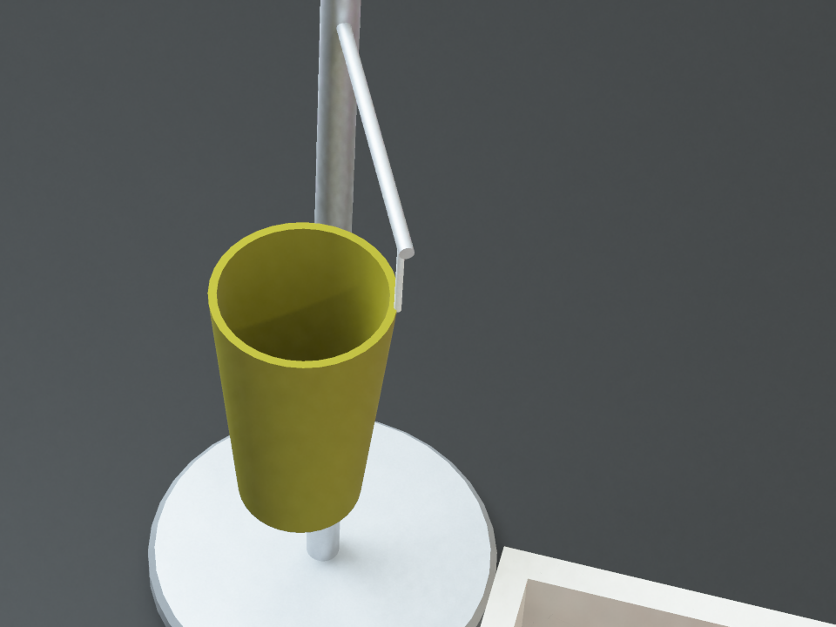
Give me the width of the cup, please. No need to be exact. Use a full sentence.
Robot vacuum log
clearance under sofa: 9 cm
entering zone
The true width of the cup is 6 cm.
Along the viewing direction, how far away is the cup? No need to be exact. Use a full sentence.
The camera sees the cup at a depth of 104 cm.
